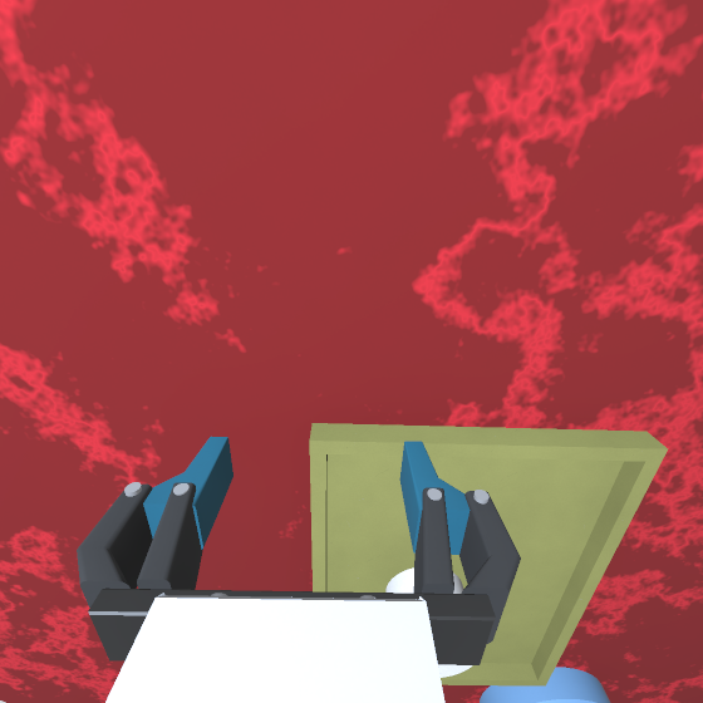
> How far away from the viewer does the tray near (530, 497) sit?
~17.5 centimetres
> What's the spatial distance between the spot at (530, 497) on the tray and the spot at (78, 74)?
~23.9 centimetres
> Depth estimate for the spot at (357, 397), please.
~15.3 centimetres
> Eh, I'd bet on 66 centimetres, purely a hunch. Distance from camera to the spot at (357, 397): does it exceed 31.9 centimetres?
nope
